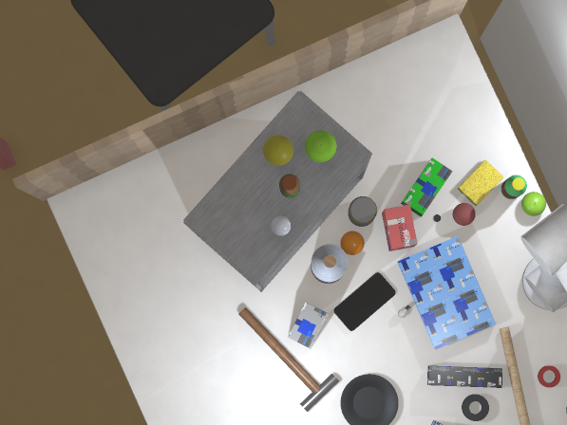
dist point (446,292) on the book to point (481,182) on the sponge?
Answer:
29 cm.
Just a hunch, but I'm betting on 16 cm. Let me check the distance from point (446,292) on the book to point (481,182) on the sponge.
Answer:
29 cm.
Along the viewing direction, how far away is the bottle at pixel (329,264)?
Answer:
424 cm.
